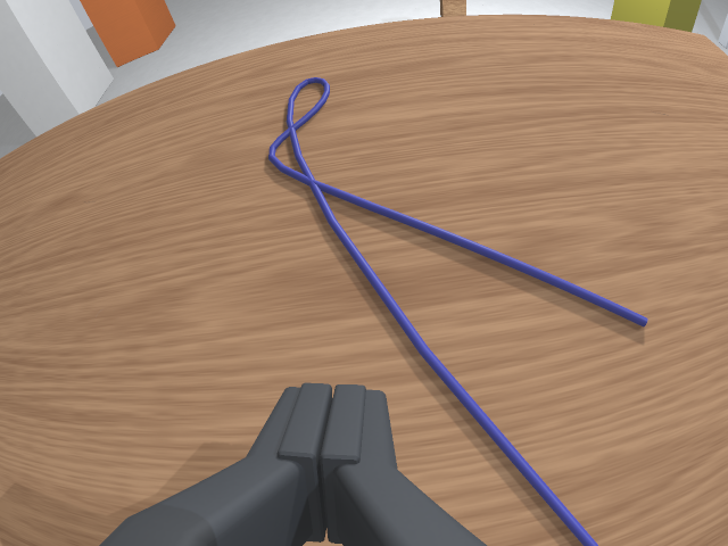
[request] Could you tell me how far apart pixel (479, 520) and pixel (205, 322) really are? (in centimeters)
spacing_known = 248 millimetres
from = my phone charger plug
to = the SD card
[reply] Roughly 11.8 cm.
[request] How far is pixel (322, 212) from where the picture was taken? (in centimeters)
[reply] Roughly 16 cm.
